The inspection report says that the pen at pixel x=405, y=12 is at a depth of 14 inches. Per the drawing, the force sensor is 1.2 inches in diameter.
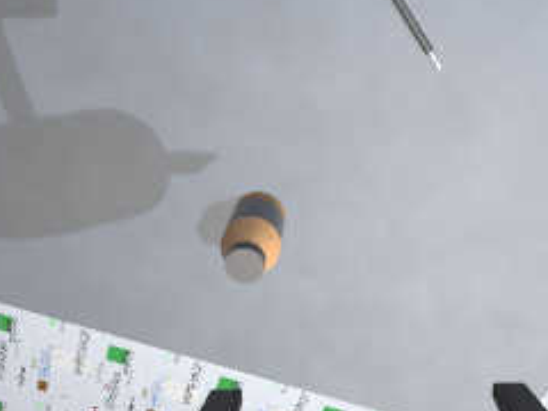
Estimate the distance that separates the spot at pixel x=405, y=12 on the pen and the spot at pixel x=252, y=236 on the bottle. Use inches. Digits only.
7.4
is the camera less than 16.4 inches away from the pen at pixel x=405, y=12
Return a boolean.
true
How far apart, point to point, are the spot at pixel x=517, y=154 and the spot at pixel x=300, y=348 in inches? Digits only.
10.2
